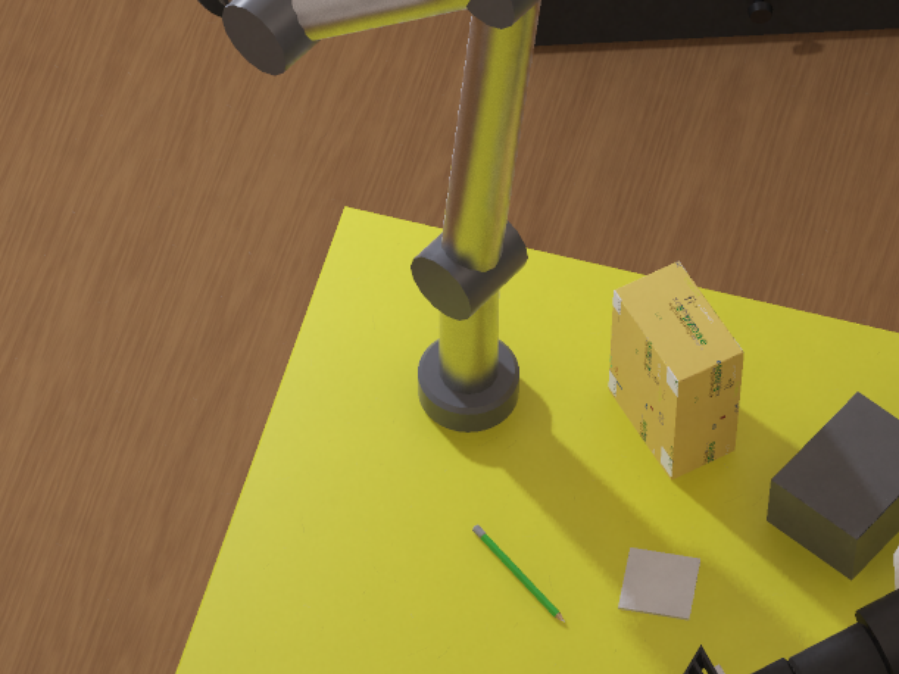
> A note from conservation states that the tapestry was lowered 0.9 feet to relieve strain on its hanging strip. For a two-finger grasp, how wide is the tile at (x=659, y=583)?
Around 0.2 feet, I'd say.
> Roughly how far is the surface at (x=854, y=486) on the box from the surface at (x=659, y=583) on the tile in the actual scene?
The distance is about 0.6 feet.
